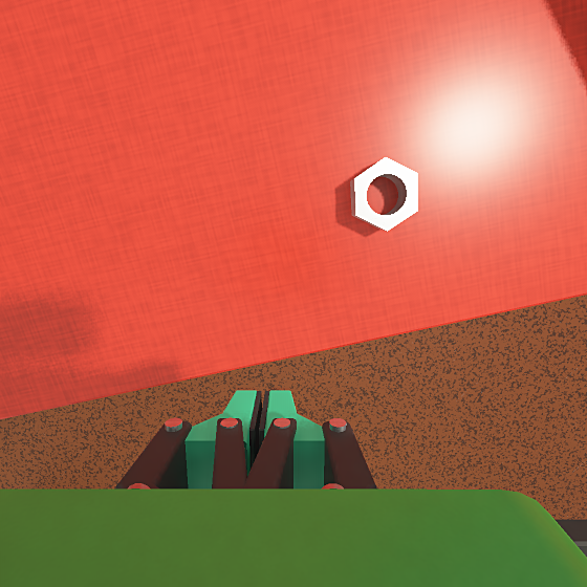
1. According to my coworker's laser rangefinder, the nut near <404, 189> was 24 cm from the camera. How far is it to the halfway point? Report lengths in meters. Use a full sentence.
That would be 0.12m.
